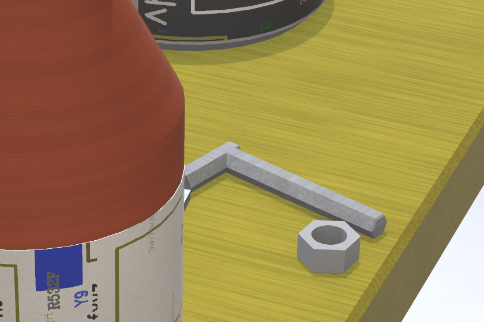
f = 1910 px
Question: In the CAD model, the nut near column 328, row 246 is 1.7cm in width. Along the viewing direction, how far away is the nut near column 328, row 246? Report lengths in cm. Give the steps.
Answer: Physical size = 1.7 cm (your figure)
Edge pixels: (297, 245), (359, 248)
Size in pixels = sqrt((359 - 297)^2 + (248 - 245)^2) = 62 px
Distance = focal length * physical size / size in pixels = 1910 * 1.7 / 62 = 52.4 cm
